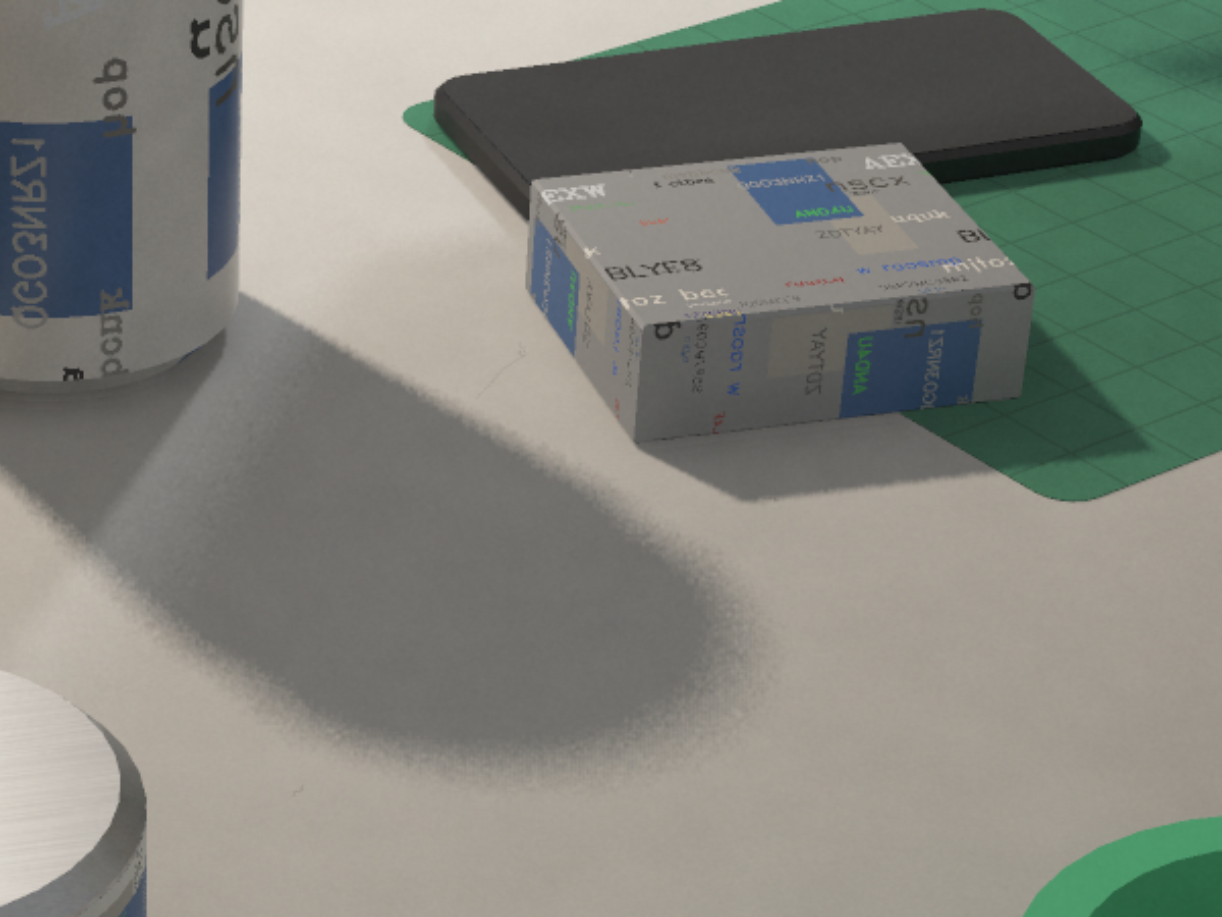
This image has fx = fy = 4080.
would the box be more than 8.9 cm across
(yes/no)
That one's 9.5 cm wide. Yes.
